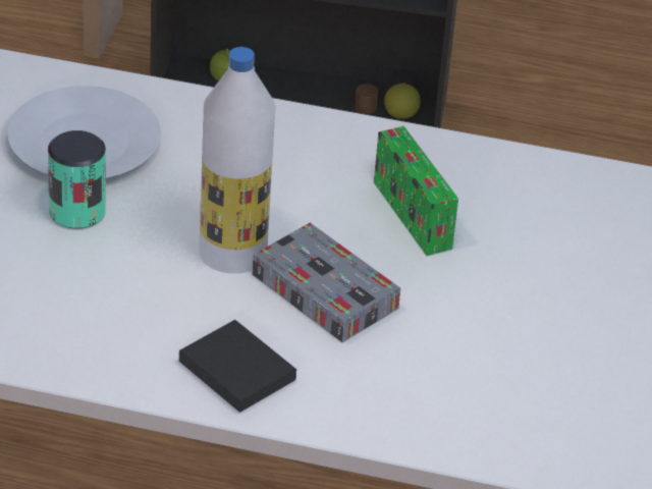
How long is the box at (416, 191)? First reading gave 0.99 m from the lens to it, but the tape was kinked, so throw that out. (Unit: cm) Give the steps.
Distance from the camera ≈ 305.5 cm
Edges: (378, 138), (452, 241)
Apparent size = sqrt((452 - 378)^2 + (241 - 138)^2) = 127 px
Focal length ≈ 2360 px
Real size = distance from the camera * apparent size / focal length = 305.5 * 127 / 2360 = 16.4 cm
